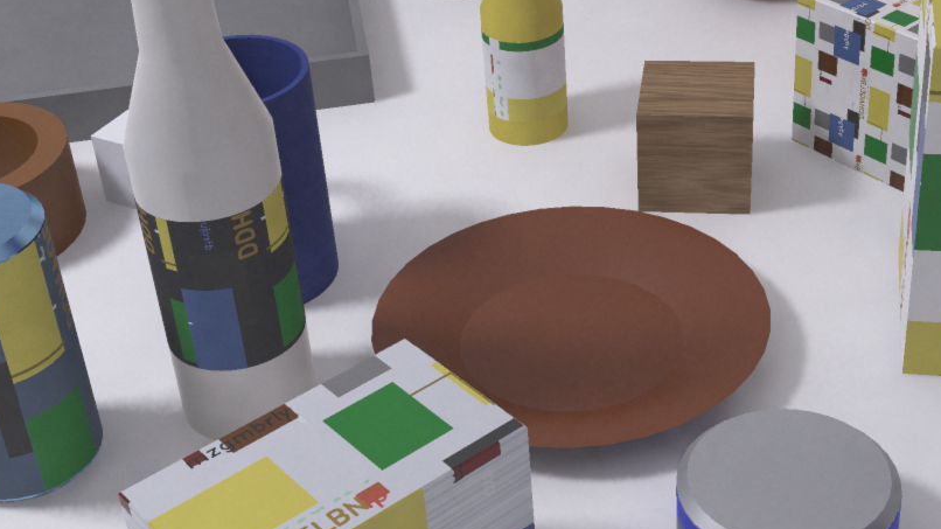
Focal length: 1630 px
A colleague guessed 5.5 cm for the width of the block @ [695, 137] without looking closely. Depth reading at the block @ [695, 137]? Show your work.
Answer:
Physical size ≈ 5.7 cm
Edges: (637, 135), (752, 138)
Size in the image = √((752 − 637)² + (138 − 135)²) = 115 px
Distance from the camera = focal length × physical size / size in the image = 1630 × 5.7 / 115 = 80.8 cm
